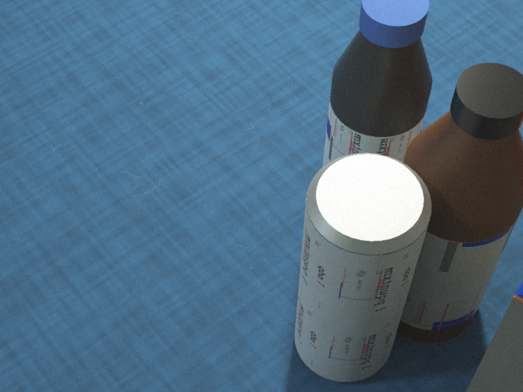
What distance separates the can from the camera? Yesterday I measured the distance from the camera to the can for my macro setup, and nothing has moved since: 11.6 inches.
11.6 inches, as you mentioned.
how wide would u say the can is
1.6 inches
